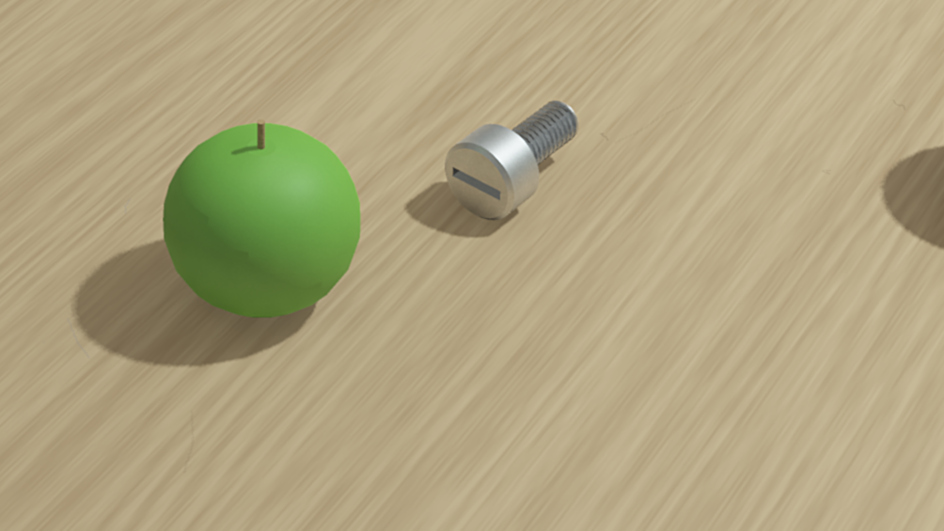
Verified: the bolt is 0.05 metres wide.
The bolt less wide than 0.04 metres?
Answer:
Nope
